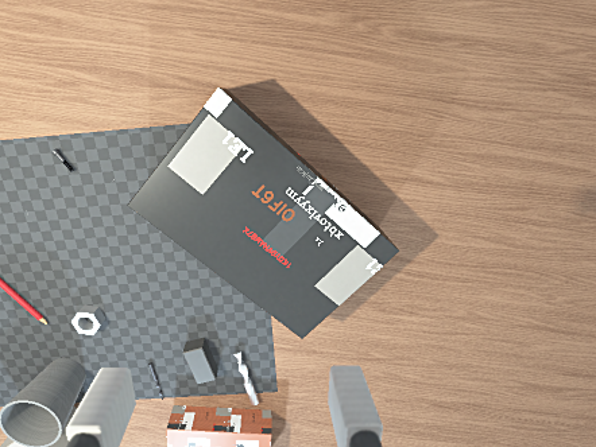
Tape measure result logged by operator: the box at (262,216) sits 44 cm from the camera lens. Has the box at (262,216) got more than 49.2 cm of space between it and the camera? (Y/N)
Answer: N
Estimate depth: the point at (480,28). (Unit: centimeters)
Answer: 48.2 cm
